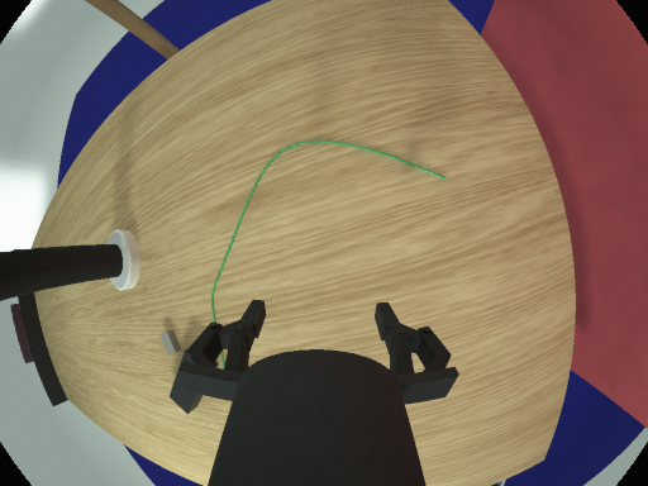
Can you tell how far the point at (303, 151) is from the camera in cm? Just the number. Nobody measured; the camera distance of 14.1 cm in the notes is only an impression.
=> 21.3
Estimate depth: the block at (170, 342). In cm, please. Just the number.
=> 24
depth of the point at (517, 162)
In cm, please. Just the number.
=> 16.9
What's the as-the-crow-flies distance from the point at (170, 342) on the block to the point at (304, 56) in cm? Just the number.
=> 38.5
